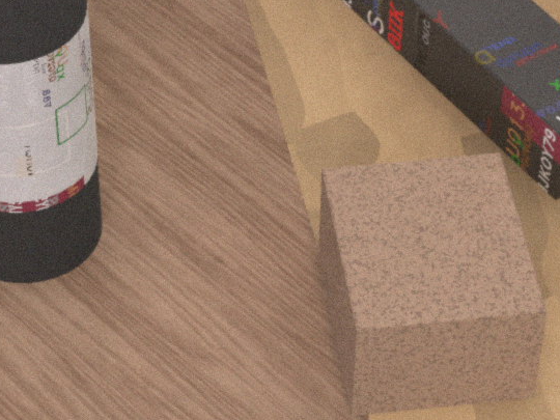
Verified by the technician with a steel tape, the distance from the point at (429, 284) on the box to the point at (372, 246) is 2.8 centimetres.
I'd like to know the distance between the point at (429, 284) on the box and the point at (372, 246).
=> 2.8 centimetres
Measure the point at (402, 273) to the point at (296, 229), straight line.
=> roughly 9.6 centimetres
